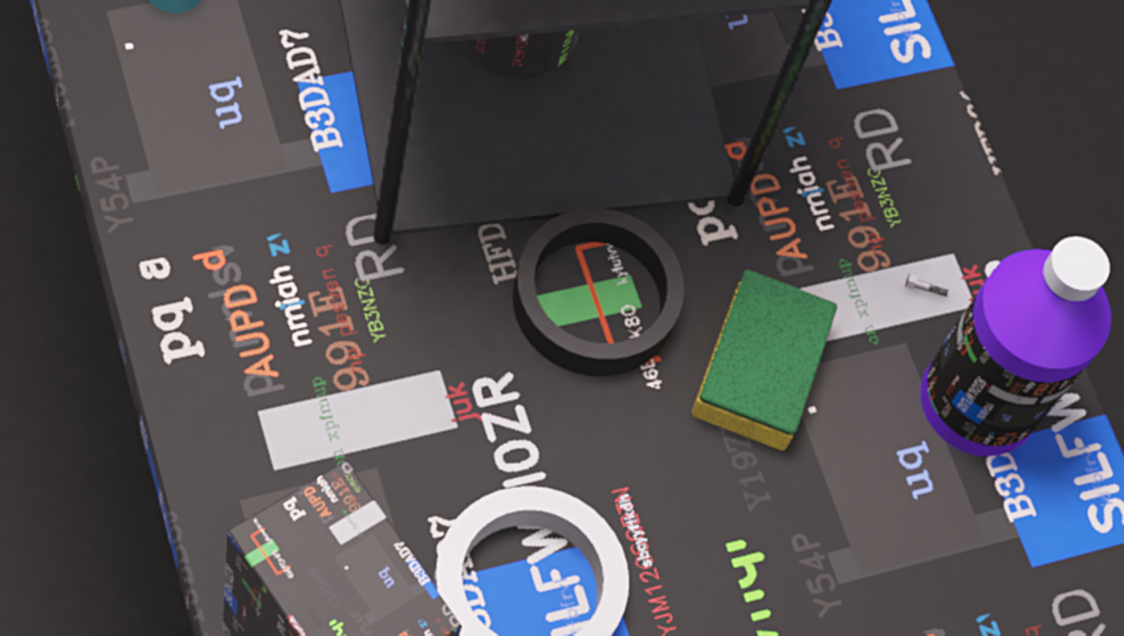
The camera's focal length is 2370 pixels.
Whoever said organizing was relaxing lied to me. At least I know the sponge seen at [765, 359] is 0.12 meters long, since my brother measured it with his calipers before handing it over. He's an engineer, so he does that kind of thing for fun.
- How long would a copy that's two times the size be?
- 0.24 meters
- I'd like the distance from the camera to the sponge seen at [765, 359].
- 1.75 meters
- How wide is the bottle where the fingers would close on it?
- 0.09 meters
